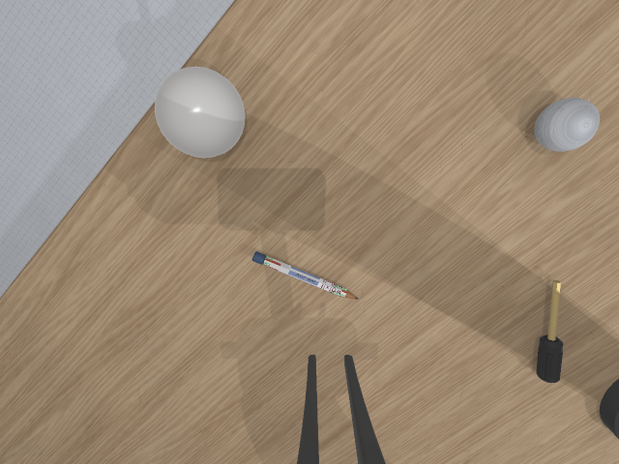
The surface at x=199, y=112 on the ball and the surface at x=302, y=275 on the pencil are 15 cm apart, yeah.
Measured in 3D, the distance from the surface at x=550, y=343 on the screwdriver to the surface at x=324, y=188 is 24.6 cm.
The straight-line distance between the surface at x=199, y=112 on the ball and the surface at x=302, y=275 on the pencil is 15 cm.
